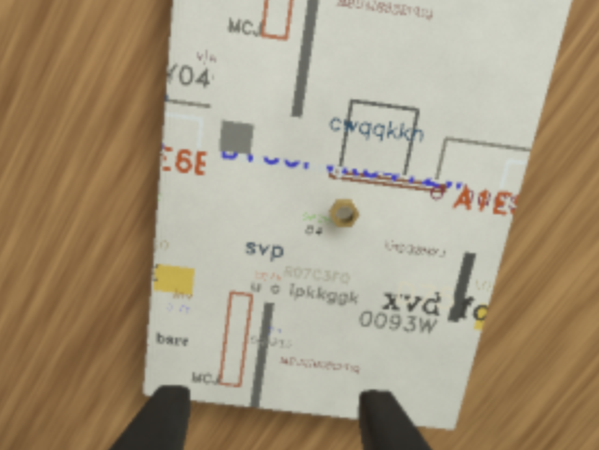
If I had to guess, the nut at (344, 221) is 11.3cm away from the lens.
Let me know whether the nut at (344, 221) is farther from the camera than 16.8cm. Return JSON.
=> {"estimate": true}
